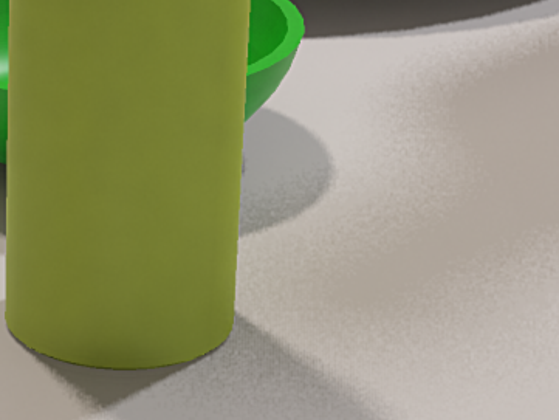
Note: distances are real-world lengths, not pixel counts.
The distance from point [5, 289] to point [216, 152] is 0.044 meters.
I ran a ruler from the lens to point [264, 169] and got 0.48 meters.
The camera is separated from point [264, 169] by 0.48 meters.
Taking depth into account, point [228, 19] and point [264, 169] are 0.094 meters apart.
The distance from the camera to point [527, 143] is 0.499 meters.
